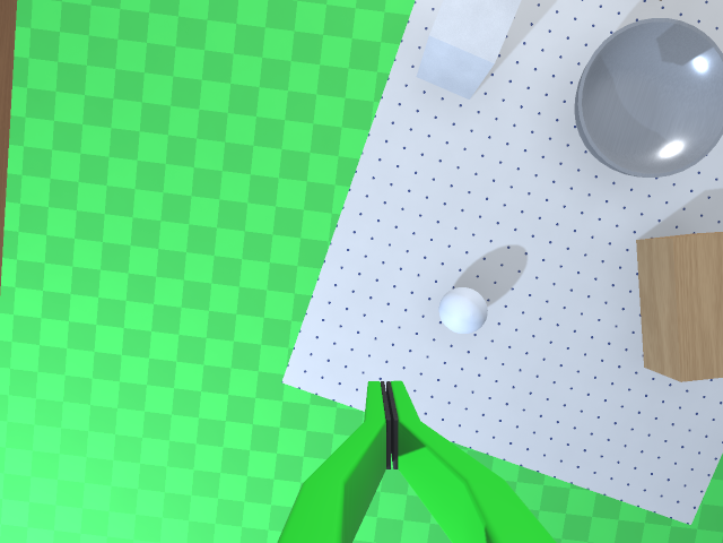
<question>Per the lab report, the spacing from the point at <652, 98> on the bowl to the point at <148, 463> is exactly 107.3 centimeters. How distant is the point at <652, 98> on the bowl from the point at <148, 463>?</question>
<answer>107.3 centimeters</answer>
